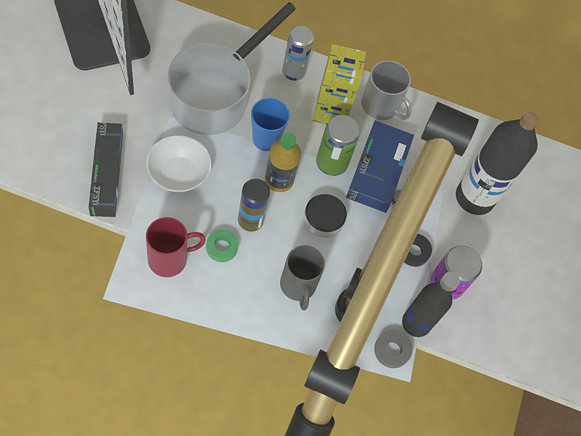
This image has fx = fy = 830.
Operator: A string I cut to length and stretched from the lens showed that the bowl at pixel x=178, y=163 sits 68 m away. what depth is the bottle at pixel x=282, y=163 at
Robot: 64 inches
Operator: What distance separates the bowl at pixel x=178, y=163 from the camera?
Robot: That 68 m doesn't fit this picture. I'd estimate 67.9 inches.
